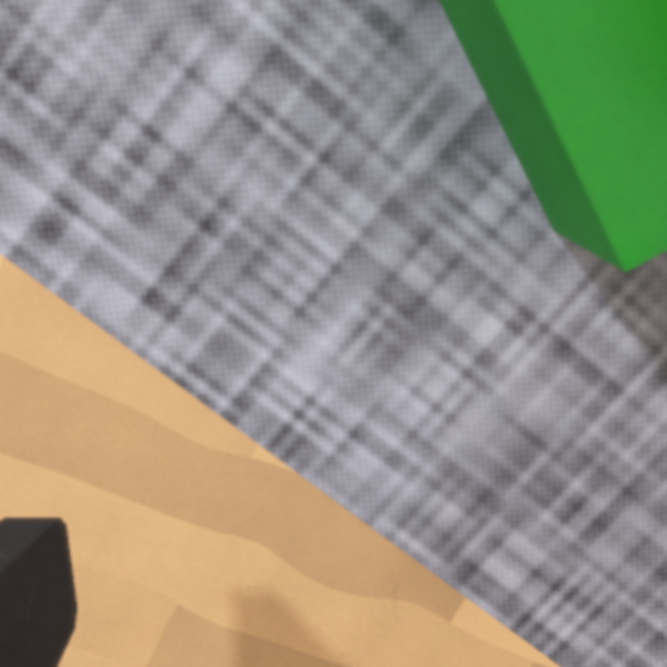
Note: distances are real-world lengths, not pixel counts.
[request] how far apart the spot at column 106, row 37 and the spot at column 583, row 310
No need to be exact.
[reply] approx. 8 centimetres
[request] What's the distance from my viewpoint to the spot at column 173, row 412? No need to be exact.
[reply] approx. 12 centimetres
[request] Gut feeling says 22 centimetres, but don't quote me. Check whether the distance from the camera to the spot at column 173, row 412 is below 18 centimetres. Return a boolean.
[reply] true
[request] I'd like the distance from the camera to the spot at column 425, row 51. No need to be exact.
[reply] approx. 11 centimetres
